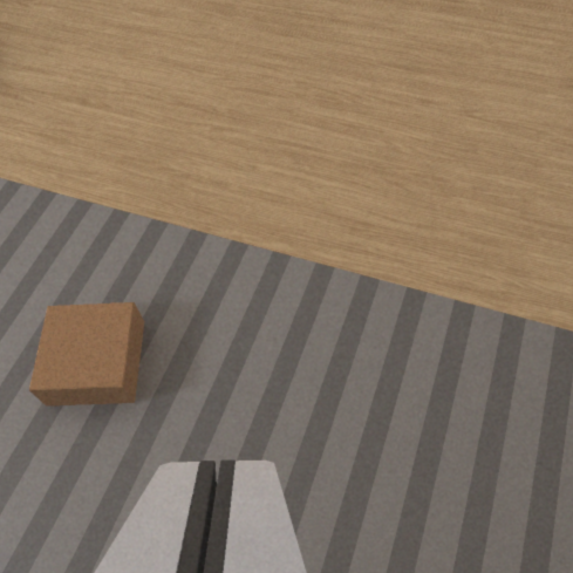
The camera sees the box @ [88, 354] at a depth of 430 mm.
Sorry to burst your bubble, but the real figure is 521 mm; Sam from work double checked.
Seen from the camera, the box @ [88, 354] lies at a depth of 521 mm.
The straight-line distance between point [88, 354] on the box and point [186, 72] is 2134 mm.
